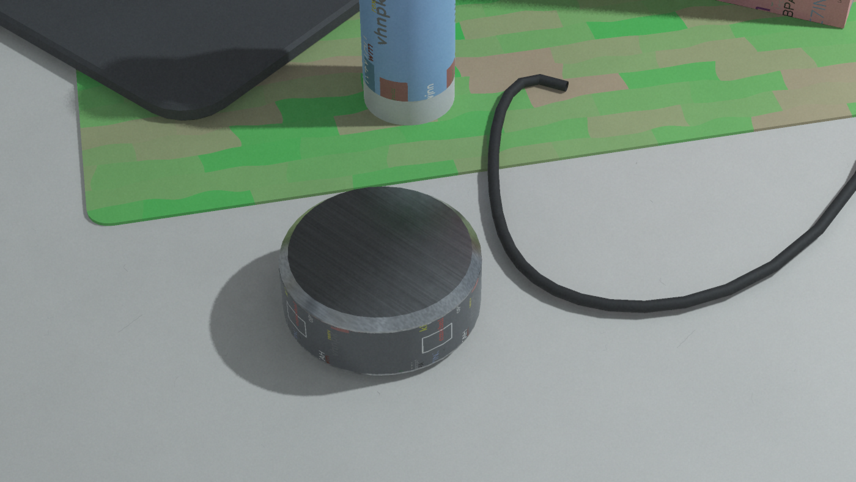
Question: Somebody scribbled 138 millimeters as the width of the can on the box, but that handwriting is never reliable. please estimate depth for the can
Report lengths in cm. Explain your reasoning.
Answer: Physical size: about 8.3 cm
Opposite edges: (280, 281), (481, 281)
Apparent size = 481 - 280 = 201 px
Focal length: about 1550 px
Distance from the camera = focal length * physical size / apparent size = 1550 * 8.3 / 201 = 64.0 cm
